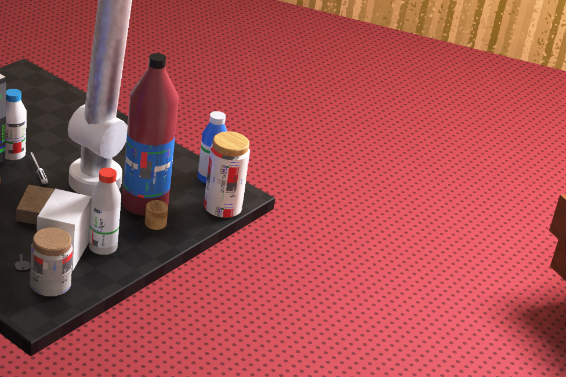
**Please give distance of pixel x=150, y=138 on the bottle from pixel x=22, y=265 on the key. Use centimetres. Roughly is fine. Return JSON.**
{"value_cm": 32}

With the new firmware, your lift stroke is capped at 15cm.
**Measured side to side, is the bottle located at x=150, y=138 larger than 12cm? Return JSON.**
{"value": false}

